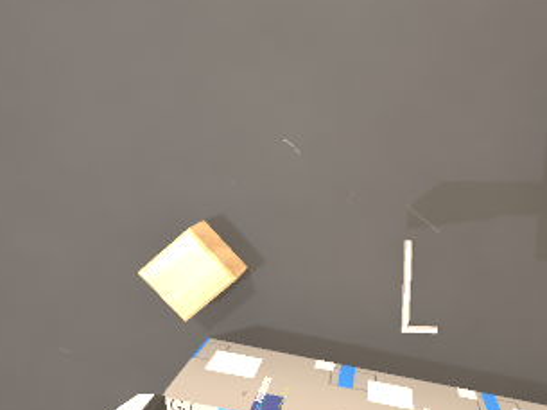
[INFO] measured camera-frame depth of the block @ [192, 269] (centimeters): 23.6
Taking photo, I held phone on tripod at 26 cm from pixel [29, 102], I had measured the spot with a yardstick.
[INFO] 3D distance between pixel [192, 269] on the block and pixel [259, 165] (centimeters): 5.4
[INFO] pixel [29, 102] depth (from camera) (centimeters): 26
